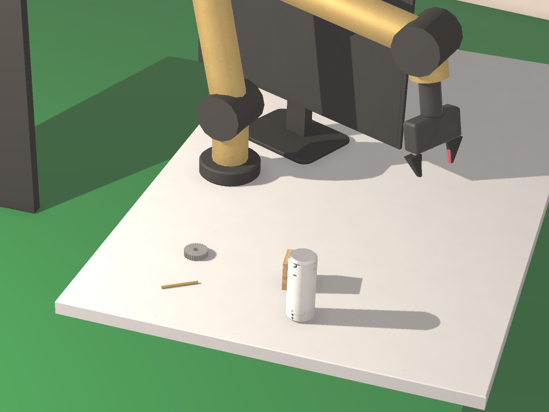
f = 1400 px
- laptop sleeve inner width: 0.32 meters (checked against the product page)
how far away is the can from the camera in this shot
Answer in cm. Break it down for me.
True size ≈ 14.0 cm
Edge pixels: (299, 322), (303, 248)
Size in pixels = √((303 - 299)² + (322 - 248)²) = 74 px
Distance from the camera = focal length × true size / size in pixels = 1400 × 14.0 / 74 = 264.9 cm
